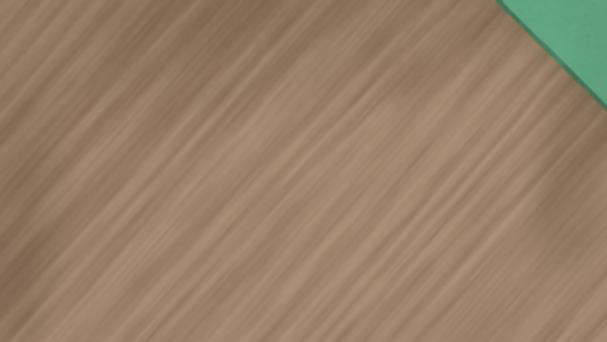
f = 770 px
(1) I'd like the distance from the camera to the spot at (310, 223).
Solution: 12.4 cm, roughly.
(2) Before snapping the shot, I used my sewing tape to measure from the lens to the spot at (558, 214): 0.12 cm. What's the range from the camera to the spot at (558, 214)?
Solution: It looks closer to 13.1 cm, so I'd double-check that 0.12 cm.
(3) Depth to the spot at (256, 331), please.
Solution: That's 12.4 cm.
